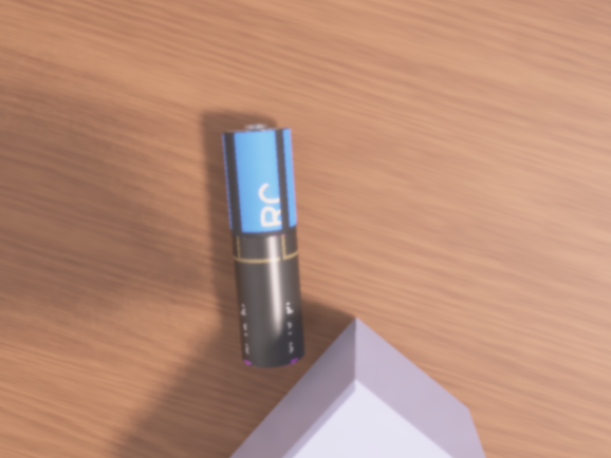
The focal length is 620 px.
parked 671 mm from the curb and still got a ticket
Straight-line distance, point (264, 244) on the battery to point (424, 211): 48 mm.
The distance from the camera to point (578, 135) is 168 mm.
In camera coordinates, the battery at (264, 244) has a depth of 163 mm.
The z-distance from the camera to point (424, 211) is 176 mm.
